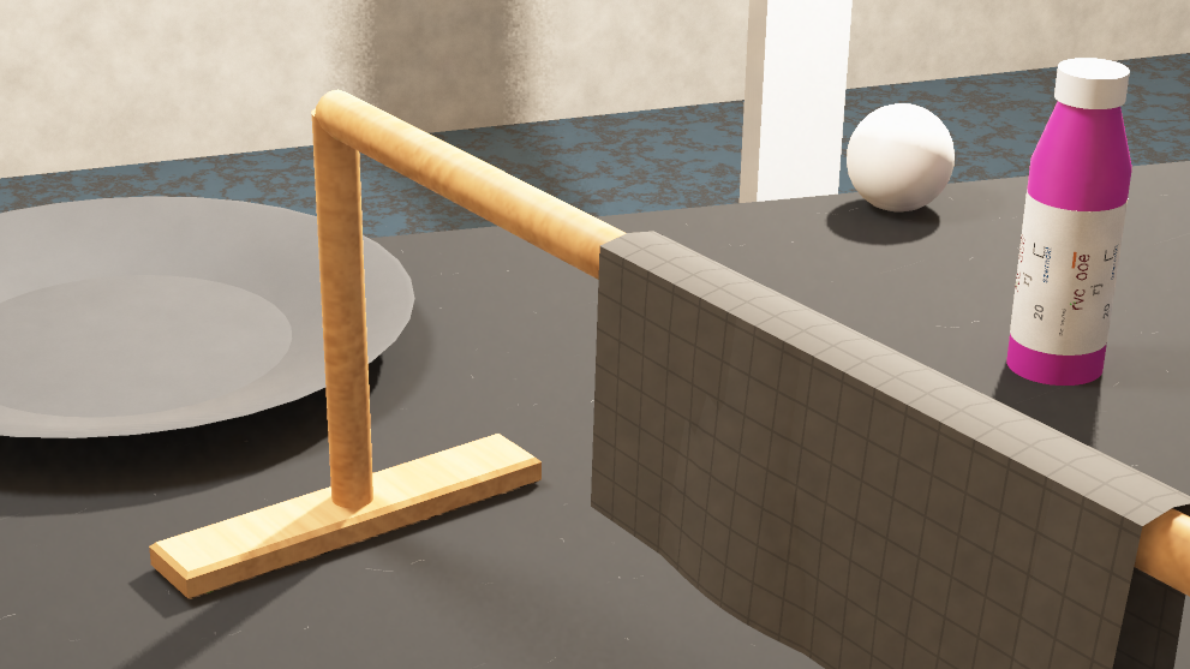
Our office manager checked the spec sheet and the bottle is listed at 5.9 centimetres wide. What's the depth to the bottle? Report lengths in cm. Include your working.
Actual size ≈ 5.9 cm, as given
Endpoints: (1024, 214), (1123, 228)
Apparent size = sqrt((1123 - 1024)^2 + (228 - 214)^2) = 100 px
Focal length ≈ 2130 px
Distance from the camera = focal length * actual size / apparent size = 2130 * 5.9 / 100 = 125.7 cm
